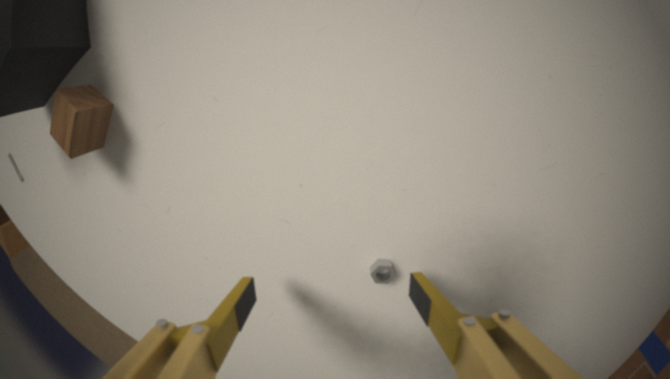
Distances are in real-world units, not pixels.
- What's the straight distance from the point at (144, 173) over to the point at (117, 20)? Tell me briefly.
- Just about 10.3 cm.
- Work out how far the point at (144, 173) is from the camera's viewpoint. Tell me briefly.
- About 13.4 cm from the camera.
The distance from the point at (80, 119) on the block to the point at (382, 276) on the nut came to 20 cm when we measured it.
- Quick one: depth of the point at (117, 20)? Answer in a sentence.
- It's 10.1 cm away.
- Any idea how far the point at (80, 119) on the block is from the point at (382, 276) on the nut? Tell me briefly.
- From what you told me, 20 cm.
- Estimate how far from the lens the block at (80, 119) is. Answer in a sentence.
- The camera is 9.6 cm from the block at (80, 119).
